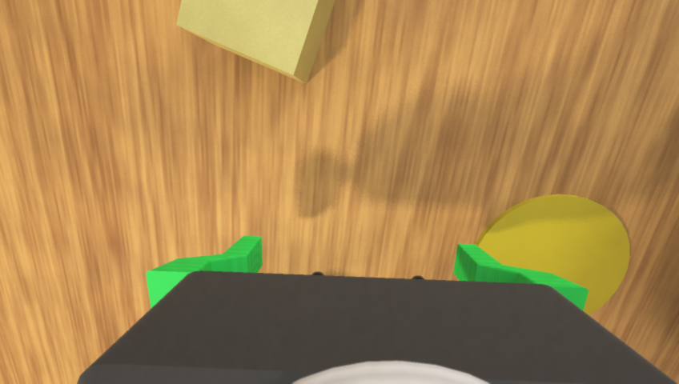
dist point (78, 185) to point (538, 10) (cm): 29
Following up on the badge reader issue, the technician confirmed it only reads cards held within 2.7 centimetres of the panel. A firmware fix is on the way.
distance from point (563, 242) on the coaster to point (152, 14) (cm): 27.5
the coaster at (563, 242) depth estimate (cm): 17
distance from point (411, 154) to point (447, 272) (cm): 8.5
